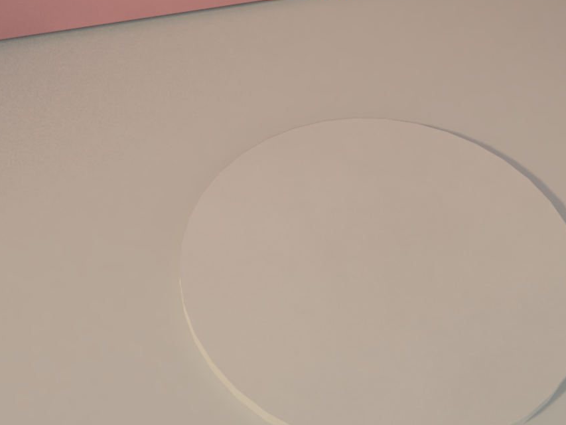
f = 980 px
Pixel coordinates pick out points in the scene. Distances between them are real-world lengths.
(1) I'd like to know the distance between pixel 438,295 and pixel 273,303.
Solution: 4 cm
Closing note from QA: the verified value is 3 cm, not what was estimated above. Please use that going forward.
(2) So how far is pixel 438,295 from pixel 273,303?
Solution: 3 cm
